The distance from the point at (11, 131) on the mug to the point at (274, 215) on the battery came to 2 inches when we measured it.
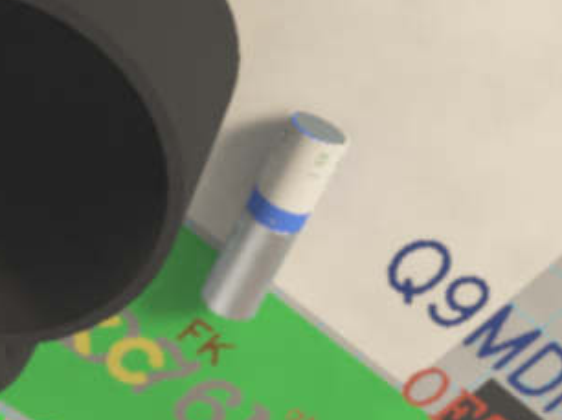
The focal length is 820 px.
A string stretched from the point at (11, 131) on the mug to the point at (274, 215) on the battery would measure 2 inches.
